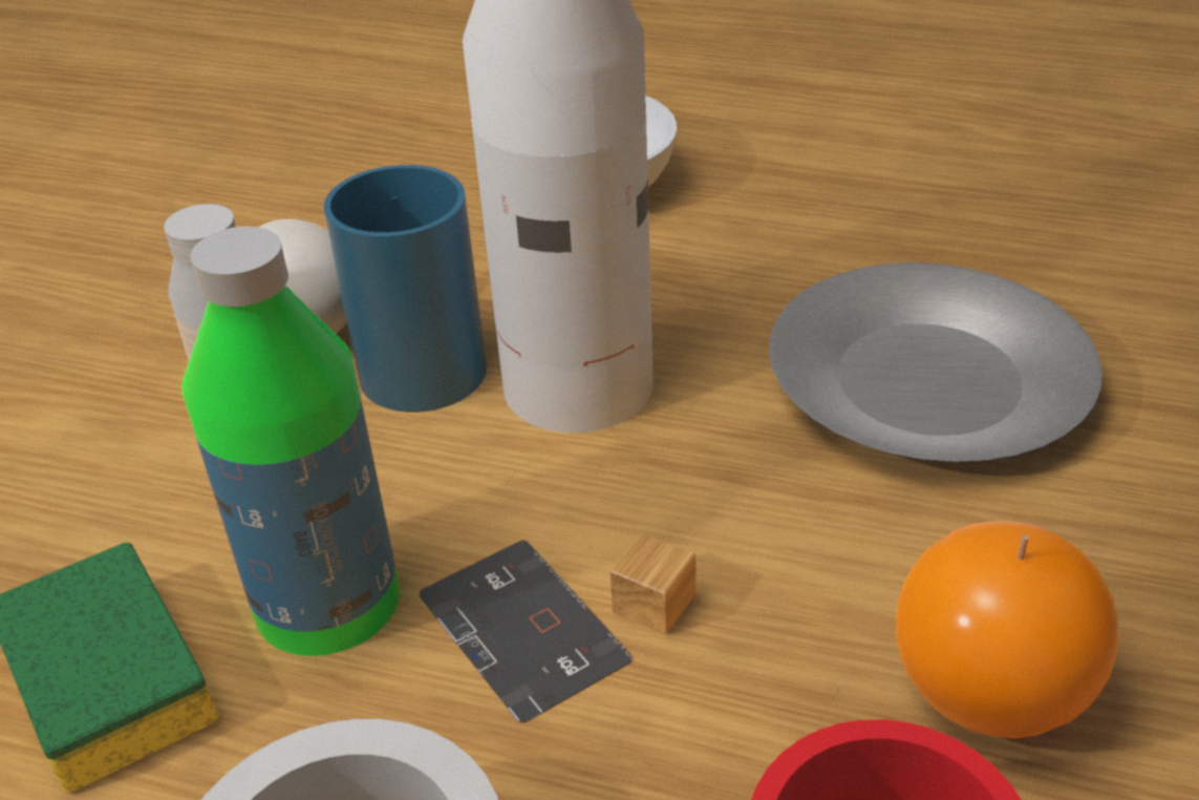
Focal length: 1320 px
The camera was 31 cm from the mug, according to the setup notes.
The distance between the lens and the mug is 31 cm.
